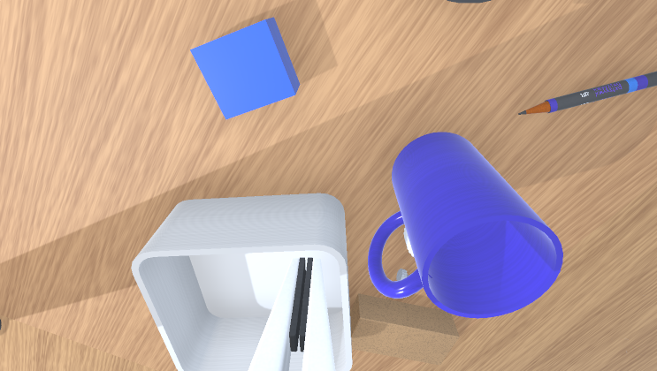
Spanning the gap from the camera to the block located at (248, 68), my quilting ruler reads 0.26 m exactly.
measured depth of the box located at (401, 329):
0.4 m
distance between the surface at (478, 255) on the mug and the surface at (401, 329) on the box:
0.17 m
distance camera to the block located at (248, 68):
0.26 m
